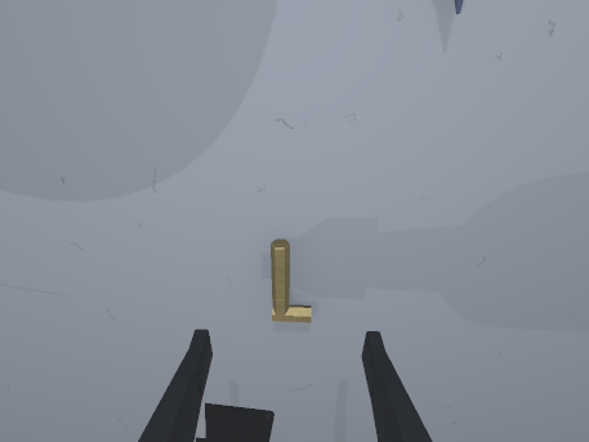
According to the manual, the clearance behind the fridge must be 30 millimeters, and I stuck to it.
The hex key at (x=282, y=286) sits 142 millimeters from the camera.
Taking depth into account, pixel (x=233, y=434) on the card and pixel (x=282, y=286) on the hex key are 156 millimeters apart.
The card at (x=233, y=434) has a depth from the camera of 229 millimeters.
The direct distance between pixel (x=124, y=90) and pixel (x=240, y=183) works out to 51 millimeters.
